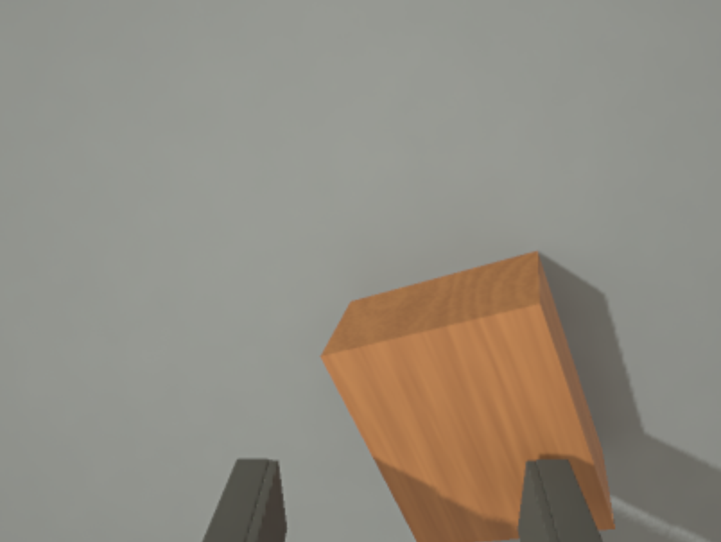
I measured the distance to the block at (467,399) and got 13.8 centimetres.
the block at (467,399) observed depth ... 13.8 centimetres
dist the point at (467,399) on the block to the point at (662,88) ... 8.4 centimetres
